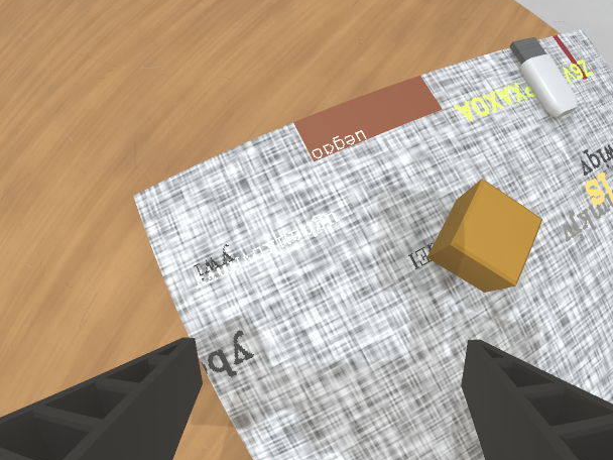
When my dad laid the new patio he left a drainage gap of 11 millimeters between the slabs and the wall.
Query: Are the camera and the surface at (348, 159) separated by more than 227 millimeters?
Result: nope
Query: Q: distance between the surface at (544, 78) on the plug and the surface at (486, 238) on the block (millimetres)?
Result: 116 millimeters
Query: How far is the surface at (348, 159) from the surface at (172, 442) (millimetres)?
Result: 138 millimeters
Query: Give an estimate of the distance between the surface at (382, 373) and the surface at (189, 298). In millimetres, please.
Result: 89 millimeters
